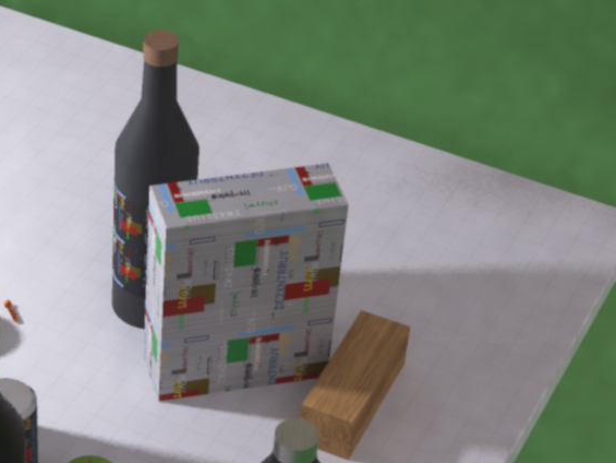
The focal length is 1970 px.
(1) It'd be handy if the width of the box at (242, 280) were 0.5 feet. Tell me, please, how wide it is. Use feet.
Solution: 0.6 feet
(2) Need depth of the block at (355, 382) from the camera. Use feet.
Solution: 5.7 feet
